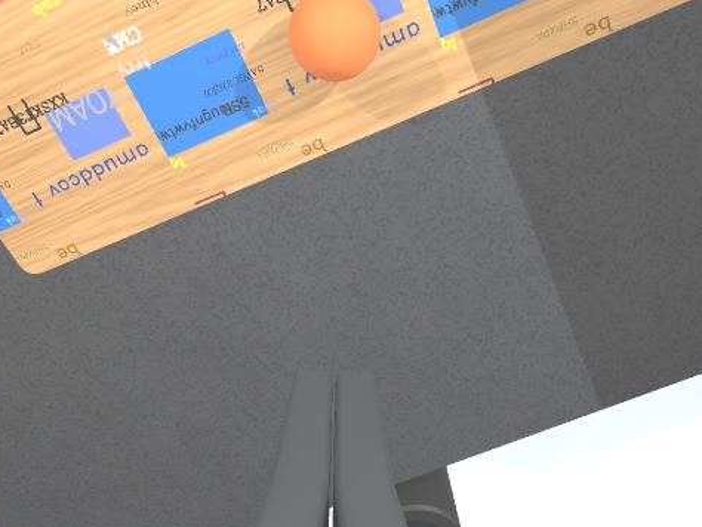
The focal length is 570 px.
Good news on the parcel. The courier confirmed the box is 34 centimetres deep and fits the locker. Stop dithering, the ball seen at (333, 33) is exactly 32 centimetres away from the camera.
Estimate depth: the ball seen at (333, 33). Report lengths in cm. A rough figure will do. That's given as 32 centimetres.
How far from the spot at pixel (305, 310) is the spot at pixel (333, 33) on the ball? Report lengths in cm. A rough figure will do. Straight line: 23 centimetres.
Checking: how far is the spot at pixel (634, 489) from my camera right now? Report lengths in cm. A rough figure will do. It's 58 centimetres away.
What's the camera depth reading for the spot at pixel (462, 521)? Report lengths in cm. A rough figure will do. That's 64 centimetres.
